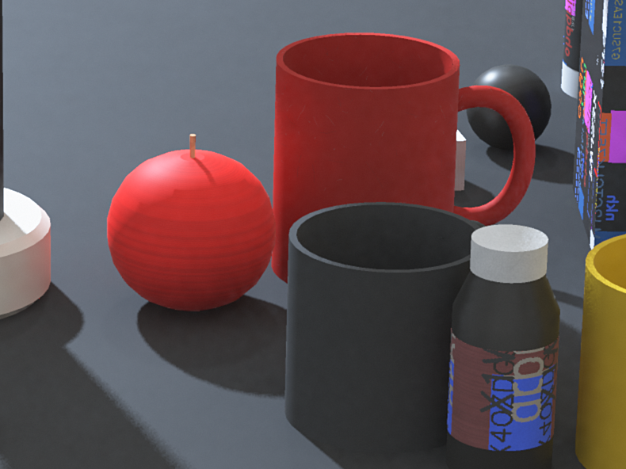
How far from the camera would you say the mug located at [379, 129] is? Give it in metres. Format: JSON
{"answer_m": 1.5}
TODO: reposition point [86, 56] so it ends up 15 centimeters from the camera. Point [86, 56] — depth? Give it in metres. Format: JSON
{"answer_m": 1.85}
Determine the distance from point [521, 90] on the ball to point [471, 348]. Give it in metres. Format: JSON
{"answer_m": 0.39}
